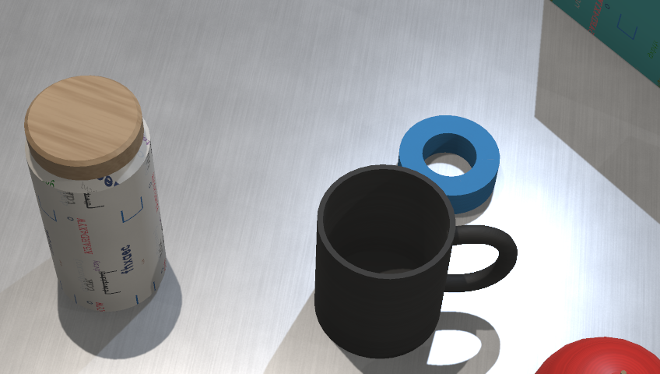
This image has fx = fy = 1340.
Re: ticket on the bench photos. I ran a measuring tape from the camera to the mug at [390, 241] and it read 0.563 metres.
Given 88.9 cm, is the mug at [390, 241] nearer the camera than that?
yes
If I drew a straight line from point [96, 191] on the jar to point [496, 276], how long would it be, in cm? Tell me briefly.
I get 16.5 cm.
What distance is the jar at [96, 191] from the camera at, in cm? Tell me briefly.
Depth: 48.1 cm.
